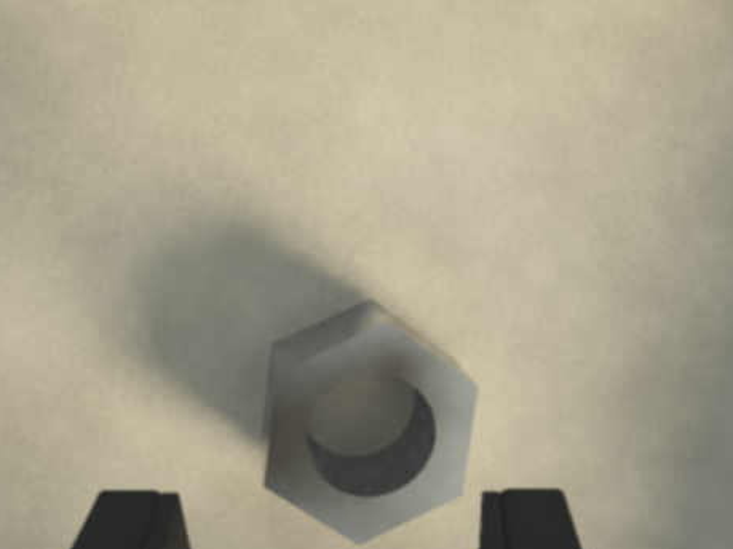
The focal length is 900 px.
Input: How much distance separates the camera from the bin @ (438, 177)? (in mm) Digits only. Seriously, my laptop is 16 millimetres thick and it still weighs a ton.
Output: 152
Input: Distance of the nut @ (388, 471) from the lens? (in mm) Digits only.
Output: 151
